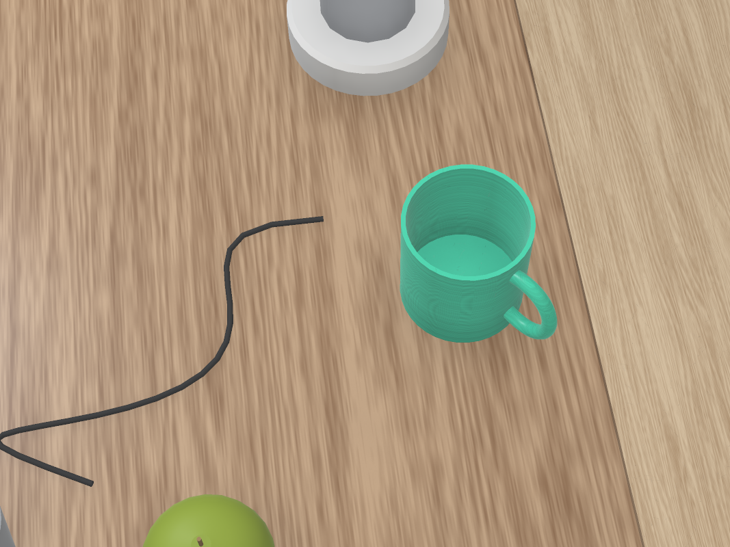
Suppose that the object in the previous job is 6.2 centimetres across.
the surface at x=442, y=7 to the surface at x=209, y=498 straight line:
41.1 centimetres
